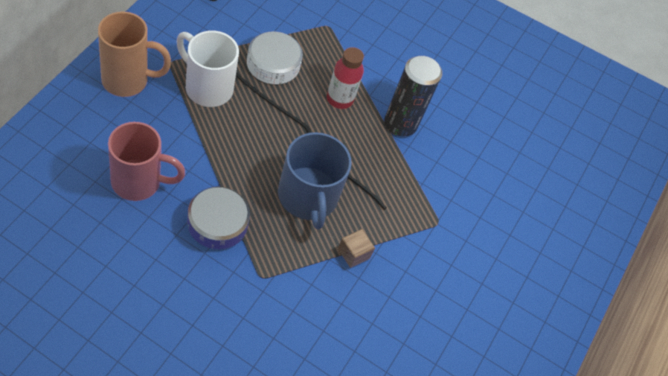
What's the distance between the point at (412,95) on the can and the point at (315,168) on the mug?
7 inches

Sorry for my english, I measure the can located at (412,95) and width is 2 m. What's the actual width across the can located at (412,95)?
About 2 inches, going by the photo. Is 2 m a typo?

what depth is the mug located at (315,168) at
49 inches

